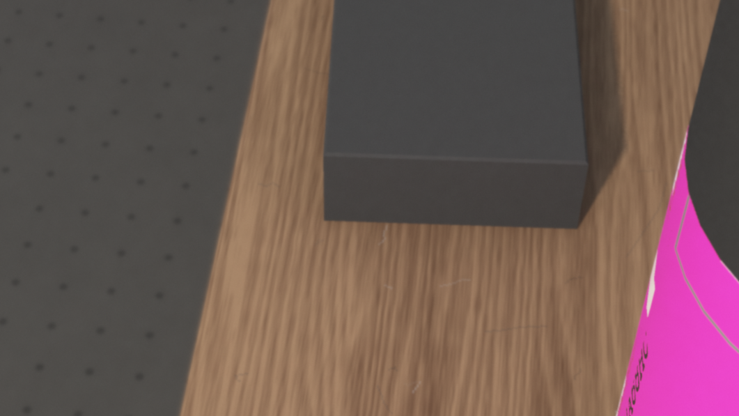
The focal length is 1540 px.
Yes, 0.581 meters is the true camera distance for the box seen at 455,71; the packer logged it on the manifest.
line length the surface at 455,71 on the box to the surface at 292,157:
0.074 meters
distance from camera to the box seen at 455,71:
0.581 meters
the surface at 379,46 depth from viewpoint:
0.589 meters
